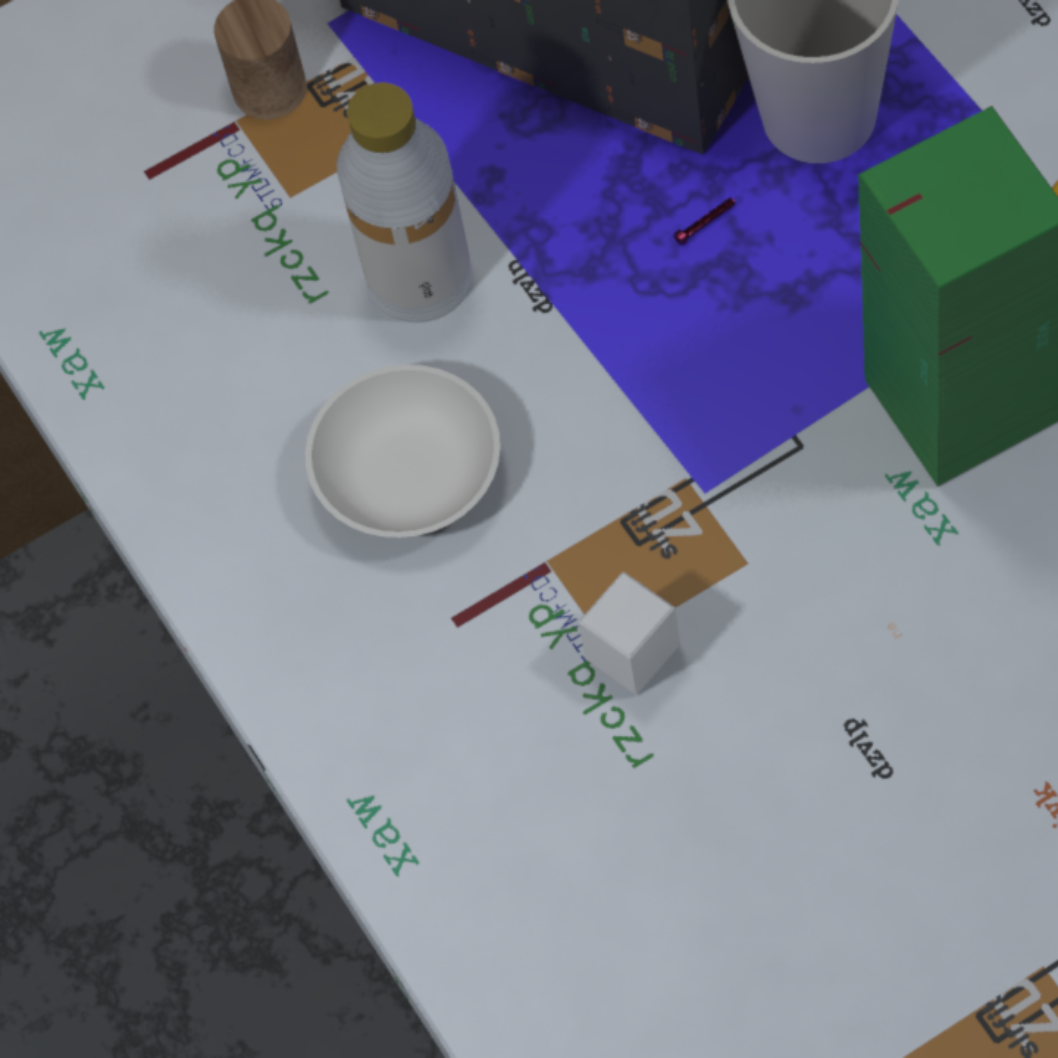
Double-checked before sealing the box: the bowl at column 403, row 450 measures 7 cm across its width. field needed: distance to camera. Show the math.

Actual size = 7.0 cm (from the question)
Endpoints: (306, 451), (498, 451)
Apparent size = 498 − 306 = 192 px
Focal length ≈ 3750 px
Depth = focal length × actual size / apparent size = 3750 × 7.0 / 192 = 136.7 cm
